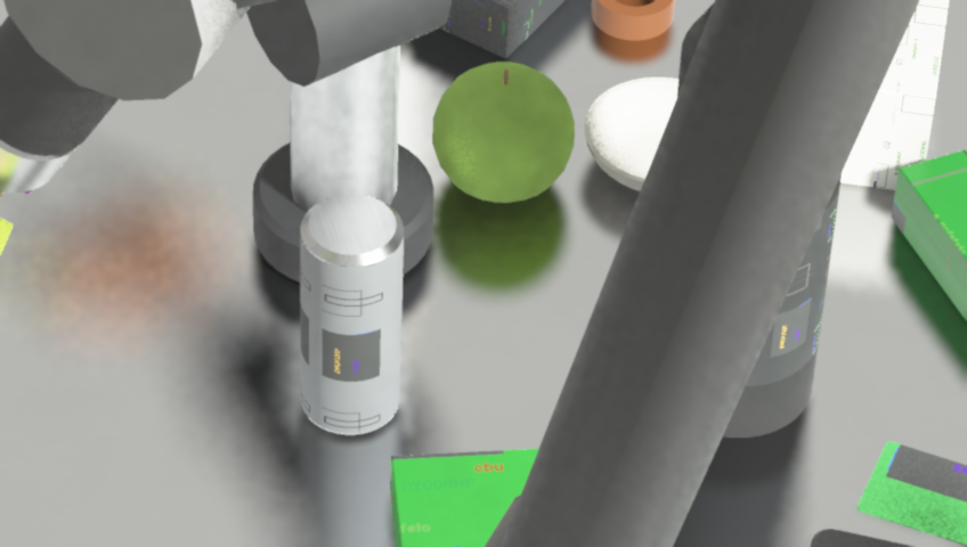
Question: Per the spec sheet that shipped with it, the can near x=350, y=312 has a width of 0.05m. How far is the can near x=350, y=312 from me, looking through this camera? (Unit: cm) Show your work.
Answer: Actual size = 5.0 cm, as given
Opposite edges: (300, 313), (400, 313)
Size in pixels = 400 - 300 = 100 px
Focal length ≈ 3760 px
Depth = focal length · actual size / size in pixels = 3760 · 5.0 / 100 = 188.0 cm
